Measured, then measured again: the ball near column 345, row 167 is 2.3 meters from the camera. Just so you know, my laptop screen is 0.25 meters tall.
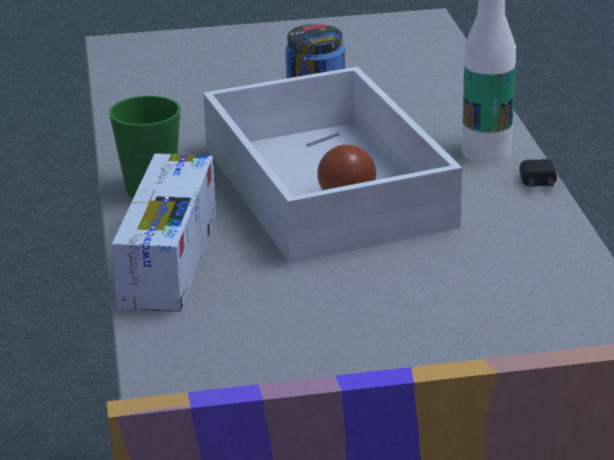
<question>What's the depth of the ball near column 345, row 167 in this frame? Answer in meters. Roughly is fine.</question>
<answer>2.3 meters</answer>
